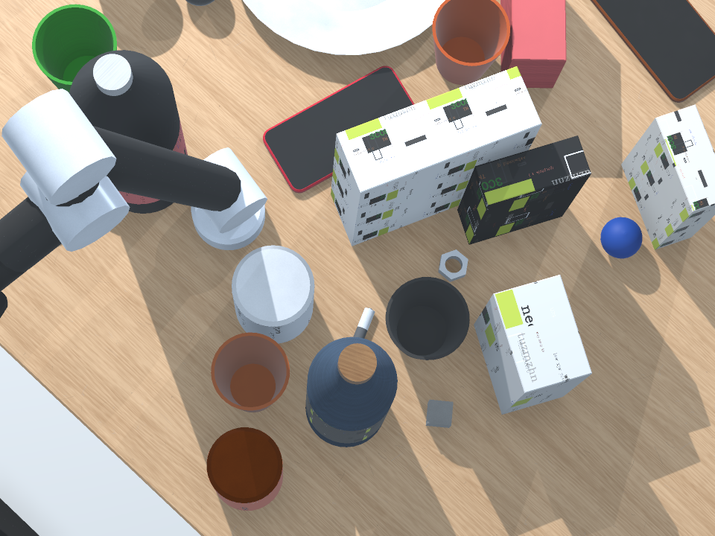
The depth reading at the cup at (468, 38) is 5.7 ft.
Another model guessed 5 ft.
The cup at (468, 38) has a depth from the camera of 5.7 ft.
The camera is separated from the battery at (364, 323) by 5.5 ft.
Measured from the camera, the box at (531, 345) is 4.9 ft away.
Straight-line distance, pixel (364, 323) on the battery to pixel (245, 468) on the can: 0.7 ft.
